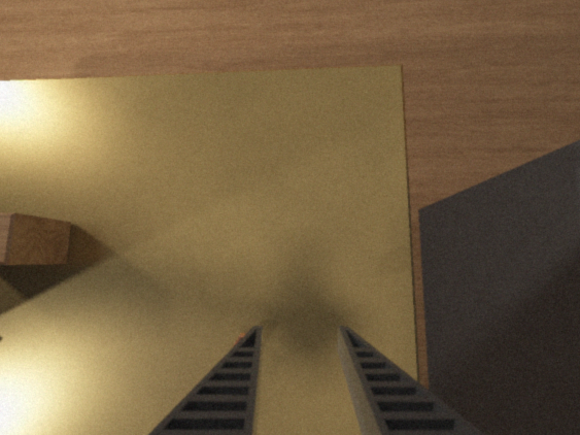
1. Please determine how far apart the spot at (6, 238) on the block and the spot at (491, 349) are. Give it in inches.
approx. 24.2 in
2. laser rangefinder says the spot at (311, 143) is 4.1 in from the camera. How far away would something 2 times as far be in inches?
8.2 in
